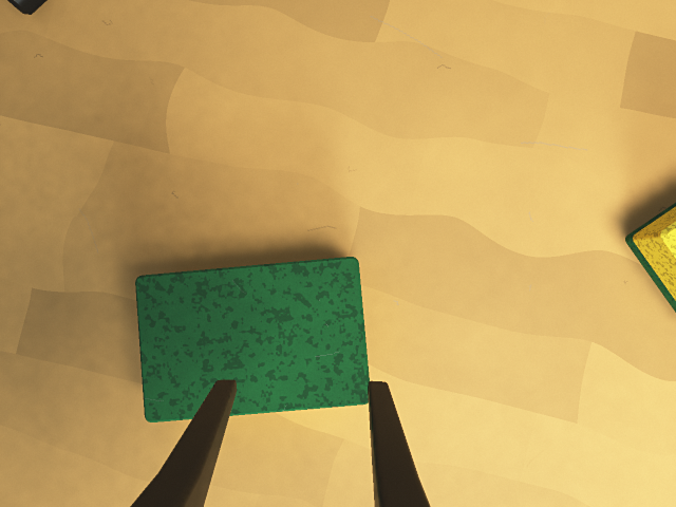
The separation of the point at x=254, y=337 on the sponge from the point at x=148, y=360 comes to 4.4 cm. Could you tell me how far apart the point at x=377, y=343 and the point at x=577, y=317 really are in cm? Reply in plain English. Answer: I get 9.4 cm.
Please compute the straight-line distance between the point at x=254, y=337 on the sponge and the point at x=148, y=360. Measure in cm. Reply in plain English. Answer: It comes to 4.4 cm.
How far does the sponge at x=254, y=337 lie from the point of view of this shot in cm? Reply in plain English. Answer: 20 cm.
